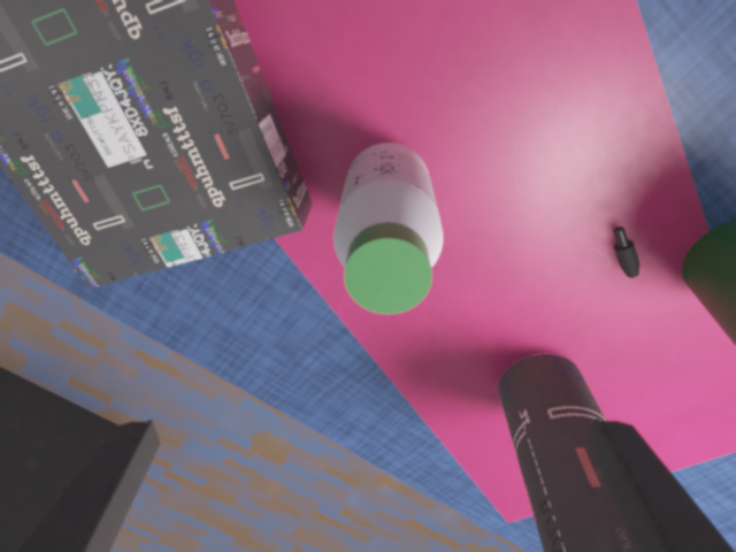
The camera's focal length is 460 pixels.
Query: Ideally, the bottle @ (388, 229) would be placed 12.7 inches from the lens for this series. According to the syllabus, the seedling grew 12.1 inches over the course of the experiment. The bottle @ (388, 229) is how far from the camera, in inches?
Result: The distance between the lens and the bottle @ (388, 229) is 6.1 inches.
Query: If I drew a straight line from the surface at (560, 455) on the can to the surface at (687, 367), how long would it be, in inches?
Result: The distance from the surface at (560, 455) on the can to the surface at (687, 367) is 5.1 inches.
